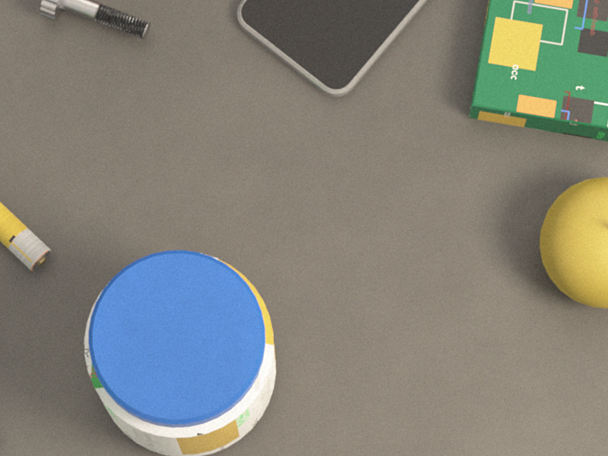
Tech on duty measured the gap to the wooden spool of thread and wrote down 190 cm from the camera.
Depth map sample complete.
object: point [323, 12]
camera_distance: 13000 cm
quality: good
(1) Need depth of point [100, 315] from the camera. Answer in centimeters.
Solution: 111.8 cm
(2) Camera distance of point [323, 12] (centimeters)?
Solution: That 13000 cm doesn't fit this picture. I'd estimate 124.3 cm.
